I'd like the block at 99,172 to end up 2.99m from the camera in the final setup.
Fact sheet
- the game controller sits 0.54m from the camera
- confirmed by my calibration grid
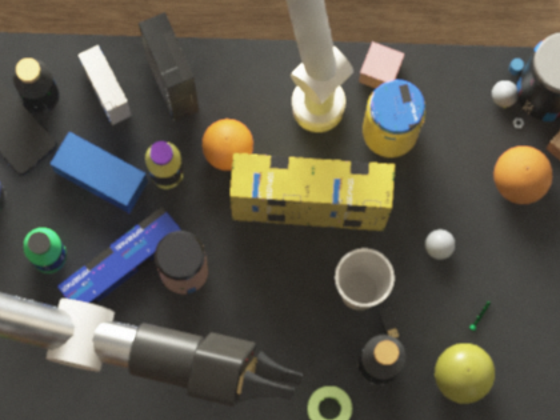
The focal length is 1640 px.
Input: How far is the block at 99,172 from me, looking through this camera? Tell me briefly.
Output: I'd say 2.22m.
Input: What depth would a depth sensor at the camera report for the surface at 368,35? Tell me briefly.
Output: Roughly 3.06m.
